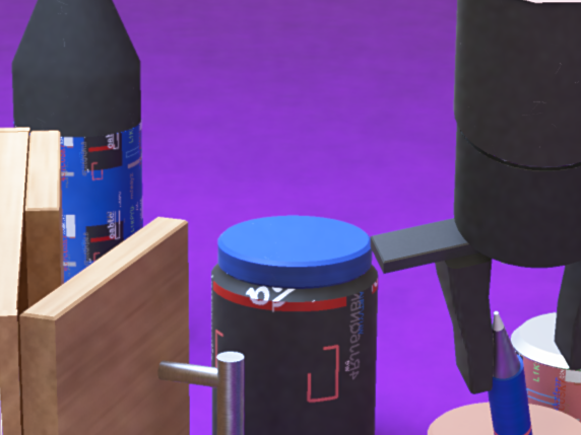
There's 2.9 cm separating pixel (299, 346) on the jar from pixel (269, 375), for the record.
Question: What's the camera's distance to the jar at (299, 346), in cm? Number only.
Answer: 134.8

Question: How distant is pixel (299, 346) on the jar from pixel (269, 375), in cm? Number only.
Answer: 2.9

